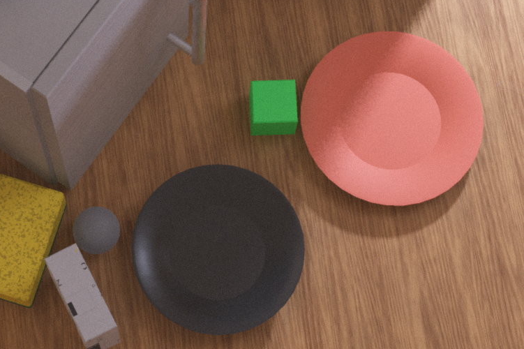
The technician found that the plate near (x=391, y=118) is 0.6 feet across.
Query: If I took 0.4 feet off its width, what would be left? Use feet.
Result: 0.2 feet
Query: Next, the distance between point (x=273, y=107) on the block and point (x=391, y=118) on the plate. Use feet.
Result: Around 0.4 feet
